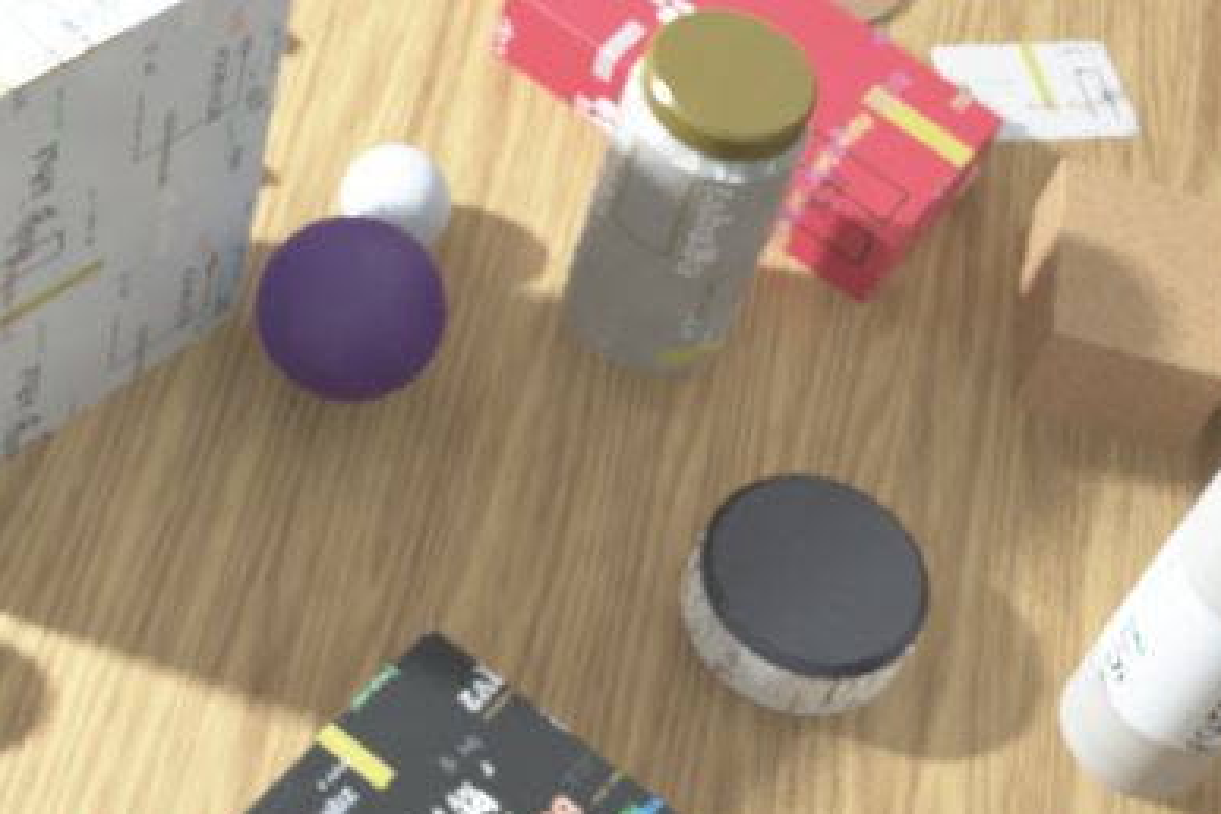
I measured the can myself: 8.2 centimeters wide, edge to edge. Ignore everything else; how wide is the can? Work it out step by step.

True size ~ 8.2 cm, as given
No estimate is needed, so the answer is 8.2 cm.
